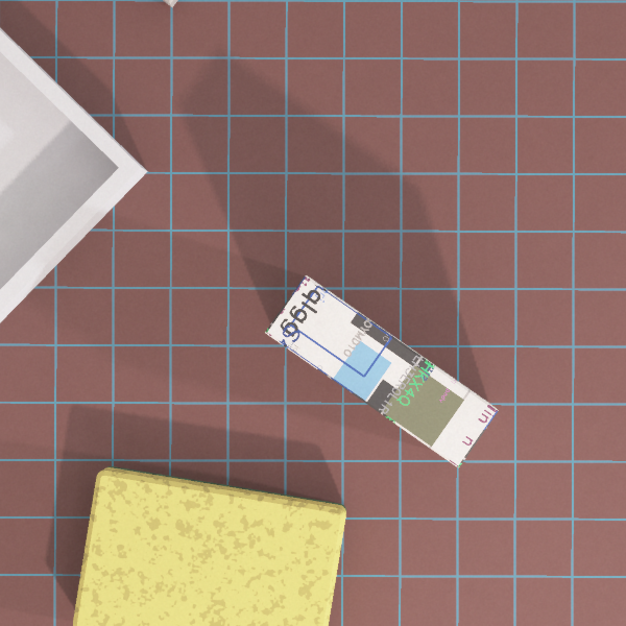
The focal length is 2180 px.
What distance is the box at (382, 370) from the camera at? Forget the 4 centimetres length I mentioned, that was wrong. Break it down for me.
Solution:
Physical size ≈ 9.1 cm
Endpoints: (285, 304), (478, 438)
Apparent size = √((478 - 285)² + (438 - 304)²) = 235 px
Distance from the camera = focal length × physical size / apparent size = 2180 × 9.1 / 235 = 84.4 cm
